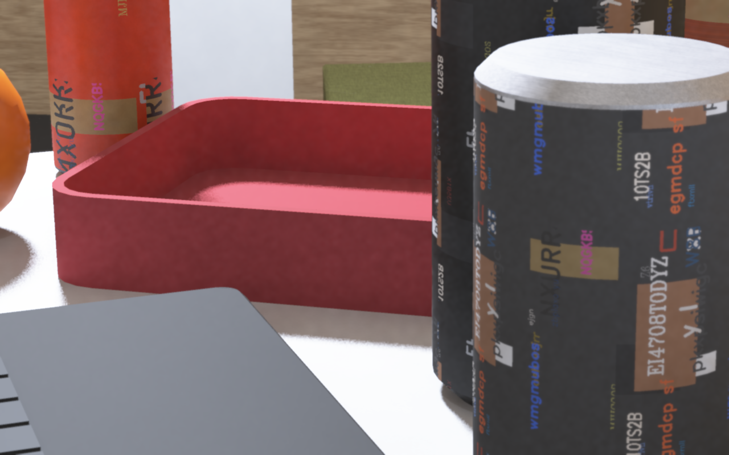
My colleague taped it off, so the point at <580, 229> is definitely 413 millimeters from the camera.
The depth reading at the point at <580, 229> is 413 millimeters.
